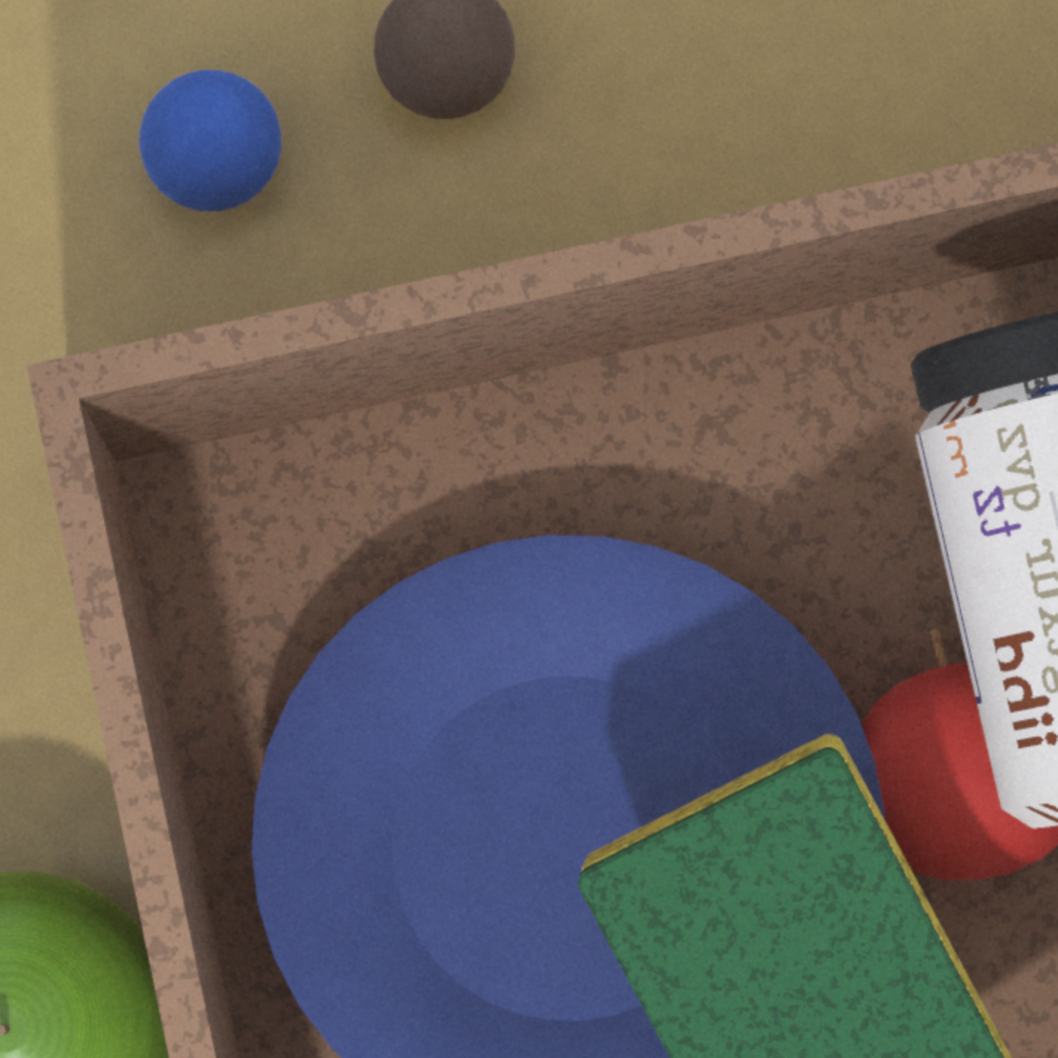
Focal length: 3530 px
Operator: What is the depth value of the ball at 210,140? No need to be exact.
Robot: The camera is 97cm from the ball at 210,140.
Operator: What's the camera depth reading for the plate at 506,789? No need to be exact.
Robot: It's about 95cm away.
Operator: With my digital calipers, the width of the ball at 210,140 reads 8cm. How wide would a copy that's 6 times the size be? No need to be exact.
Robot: That comes to 48cm.
